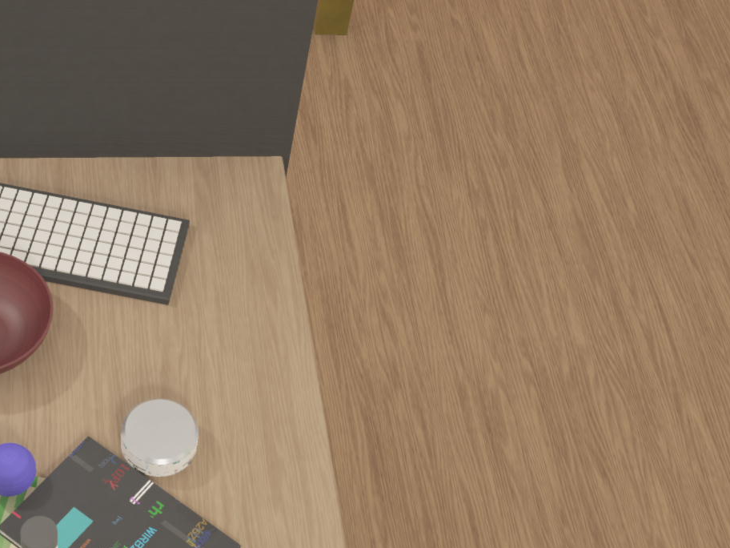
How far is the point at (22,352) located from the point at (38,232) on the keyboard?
Close to 0.18m.
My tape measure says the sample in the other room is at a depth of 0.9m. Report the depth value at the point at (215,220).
Close to 1.75m.
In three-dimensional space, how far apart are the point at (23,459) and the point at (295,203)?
It comes to 1.37m.
